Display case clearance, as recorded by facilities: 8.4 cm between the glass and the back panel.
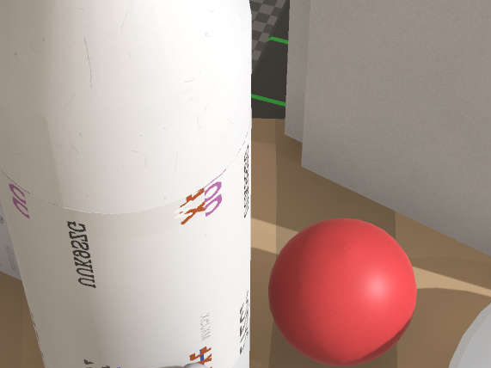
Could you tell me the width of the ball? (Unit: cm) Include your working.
Depth ≈ 45.2 cm
Endpoints: (270, 310), (413, 274)
Size in the image = √((413 − 270)² + (310 − 274)²) = 147 px
Focal length ≈ 1210 px
True size = depth × size in the image ÷ focal length = 45.2 × 147 ÷ 1210 = 5.5 cm
